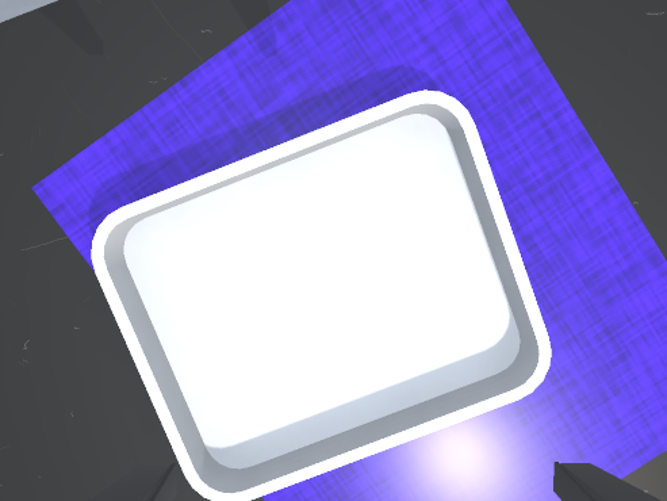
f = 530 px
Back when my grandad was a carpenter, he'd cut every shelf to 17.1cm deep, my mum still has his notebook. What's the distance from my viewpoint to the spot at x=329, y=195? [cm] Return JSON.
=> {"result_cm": 36.4}
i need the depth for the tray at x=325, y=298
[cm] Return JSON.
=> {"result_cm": 36.8}
